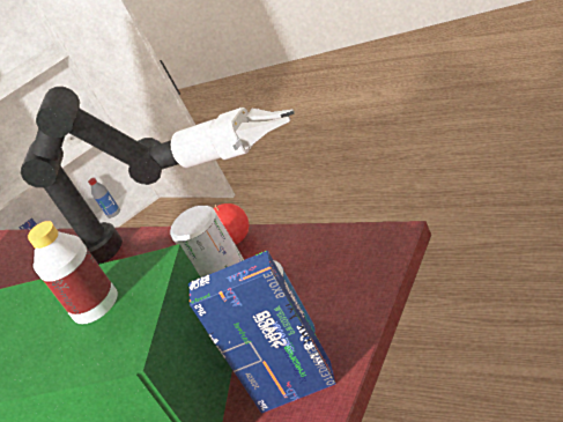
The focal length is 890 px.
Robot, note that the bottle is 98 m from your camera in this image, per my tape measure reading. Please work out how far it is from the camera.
It looks closer to 97.7 cm, so I'd double-check that 98 m.
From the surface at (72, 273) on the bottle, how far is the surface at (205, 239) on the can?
22.5 cm
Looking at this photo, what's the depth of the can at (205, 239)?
115.9 cm
